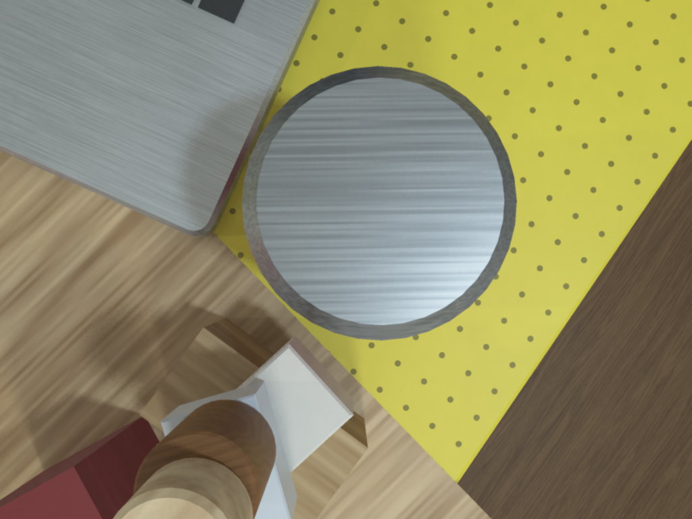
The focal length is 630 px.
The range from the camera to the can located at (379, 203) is 148 mm.
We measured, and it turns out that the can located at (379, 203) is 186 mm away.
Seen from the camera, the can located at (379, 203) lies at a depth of 186 mm.
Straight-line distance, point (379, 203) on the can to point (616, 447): 1202 mm.
